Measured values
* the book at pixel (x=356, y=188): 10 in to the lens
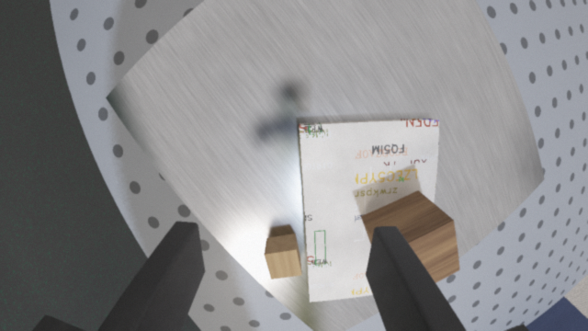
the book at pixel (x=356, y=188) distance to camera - 10 in.
